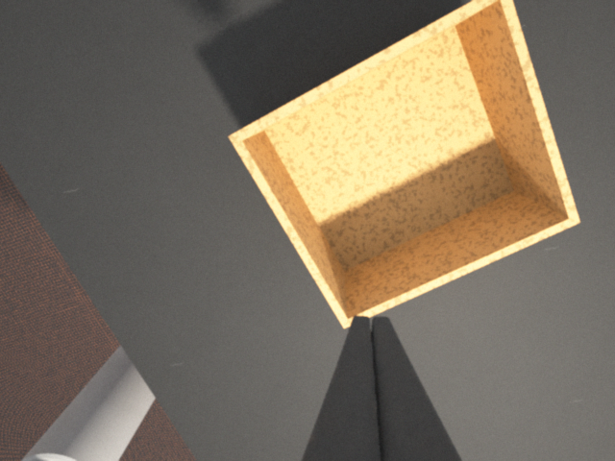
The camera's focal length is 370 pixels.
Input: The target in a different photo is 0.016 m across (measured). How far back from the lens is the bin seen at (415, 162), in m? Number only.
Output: 0.31
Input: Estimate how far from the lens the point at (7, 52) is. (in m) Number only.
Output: 0.3
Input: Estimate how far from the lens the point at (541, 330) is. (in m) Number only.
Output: 0.36
